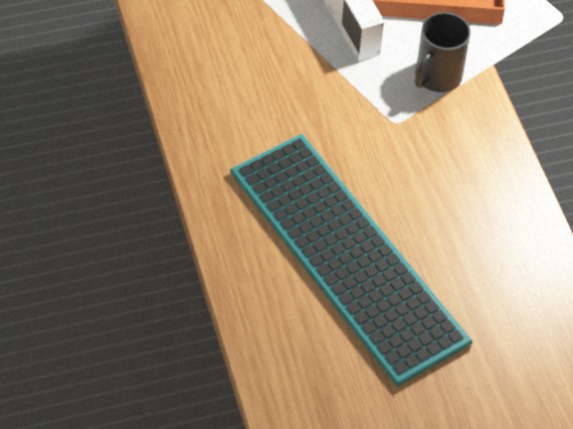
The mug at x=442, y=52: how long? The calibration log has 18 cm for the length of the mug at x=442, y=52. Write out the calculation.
Actual size = 18.0 cm (from the question)
There's nothing to calculate: the length is 18.0 cm.
